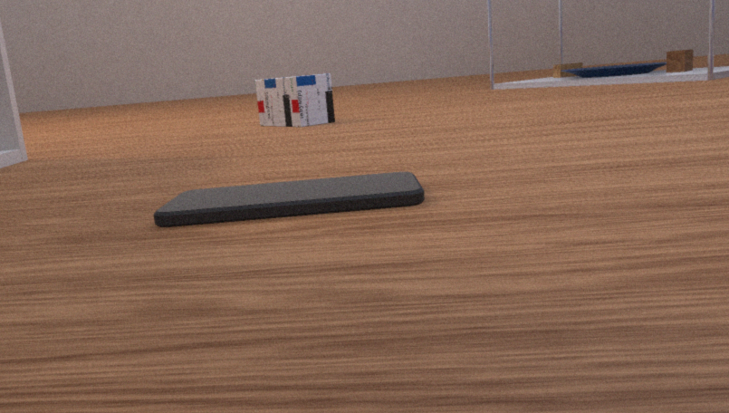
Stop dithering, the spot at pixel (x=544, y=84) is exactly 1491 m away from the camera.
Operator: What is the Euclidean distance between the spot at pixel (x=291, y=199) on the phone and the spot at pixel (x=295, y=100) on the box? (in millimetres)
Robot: 607 millimetres
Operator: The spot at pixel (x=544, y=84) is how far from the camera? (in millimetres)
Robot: It looks closer to 1491 millimetres, so I'd double-check that 1491 m.
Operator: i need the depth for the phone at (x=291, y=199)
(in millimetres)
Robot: 336 millimetres
